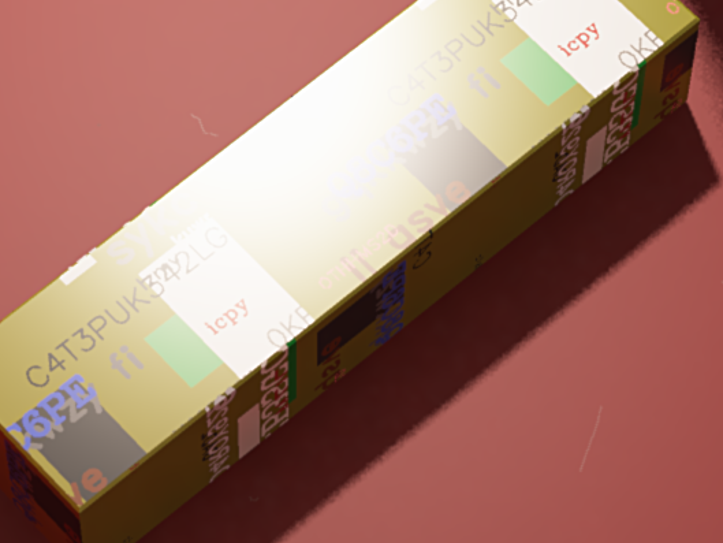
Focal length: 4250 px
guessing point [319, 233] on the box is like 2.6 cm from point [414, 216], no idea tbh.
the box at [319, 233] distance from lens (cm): 96.3
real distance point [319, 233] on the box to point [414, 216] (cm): 2.2
